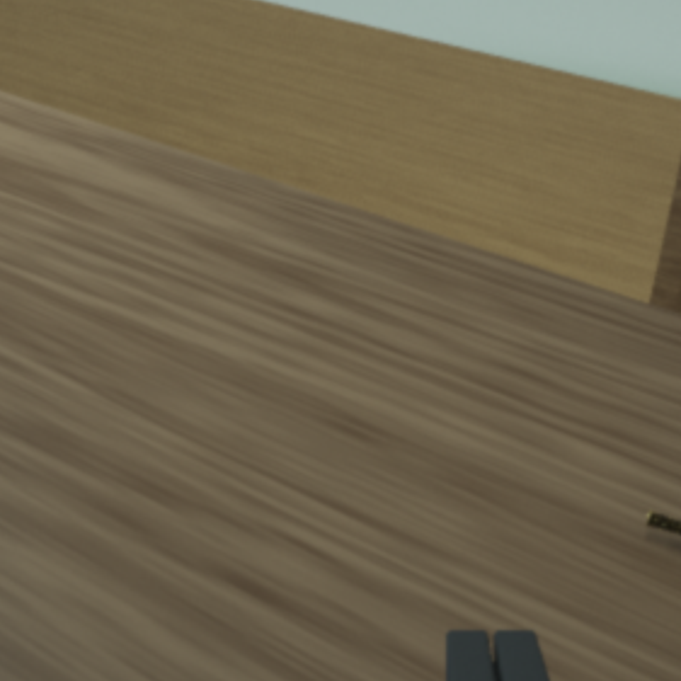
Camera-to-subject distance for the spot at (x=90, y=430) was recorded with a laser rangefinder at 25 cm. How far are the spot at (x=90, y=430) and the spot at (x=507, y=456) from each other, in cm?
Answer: 10.1 cm
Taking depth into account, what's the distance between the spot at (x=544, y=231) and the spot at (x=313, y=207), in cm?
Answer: 168.9 cm
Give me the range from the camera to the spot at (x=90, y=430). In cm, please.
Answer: 25 cm
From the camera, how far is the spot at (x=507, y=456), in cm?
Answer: 24.8 cm
